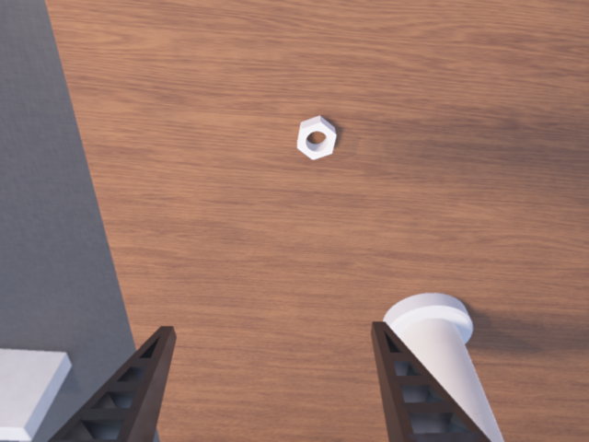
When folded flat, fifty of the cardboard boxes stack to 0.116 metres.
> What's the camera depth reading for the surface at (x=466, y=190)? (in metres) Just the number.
0.32
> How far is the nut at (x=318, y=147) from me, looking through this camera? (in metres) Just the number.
0.291
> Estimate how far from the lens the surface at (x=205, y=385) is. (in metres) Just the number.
0.495
